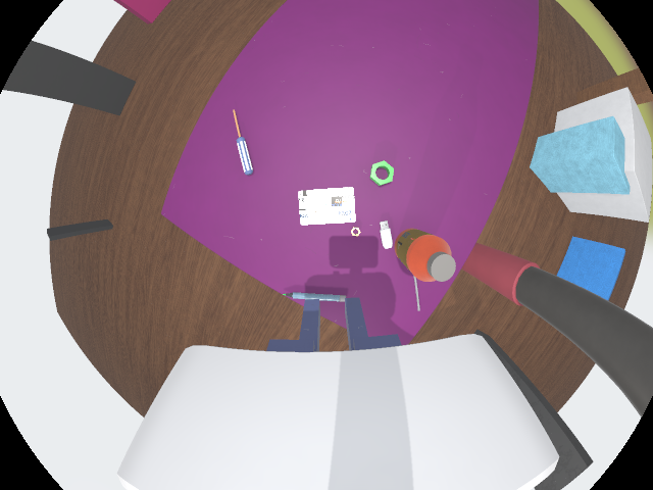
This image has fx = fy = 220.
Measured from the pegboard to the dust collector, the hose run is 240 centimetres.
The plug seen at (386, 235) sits 32.9 centimetres from the camera.
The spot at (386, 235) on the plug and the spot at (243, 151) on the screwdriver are 26.2 centimetres apart.
